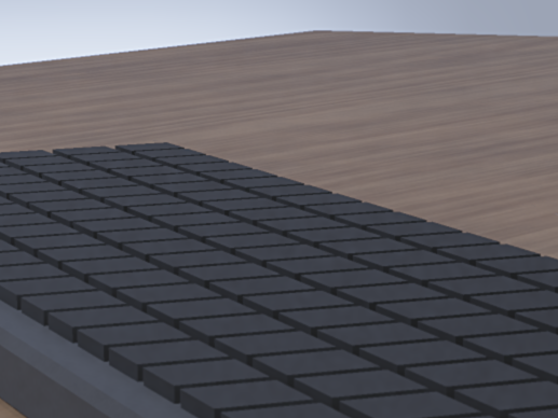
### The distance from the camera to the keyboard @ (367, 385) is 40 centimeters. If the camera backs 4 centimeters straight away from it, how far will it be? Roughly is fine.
44 centimeters

